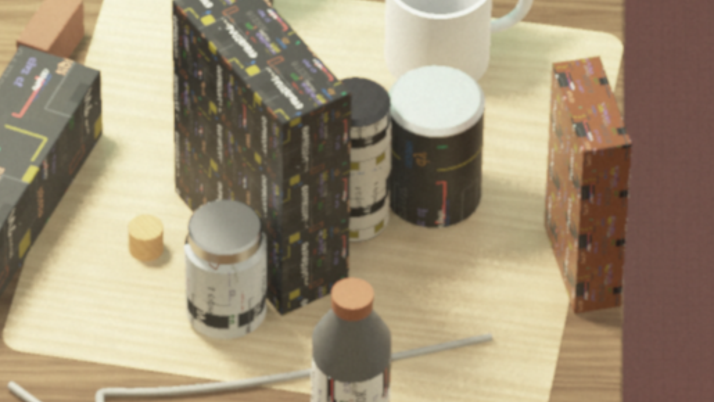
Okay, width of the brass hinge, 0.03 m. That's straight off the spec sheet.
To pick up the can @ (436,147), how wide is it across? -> 0.07 m
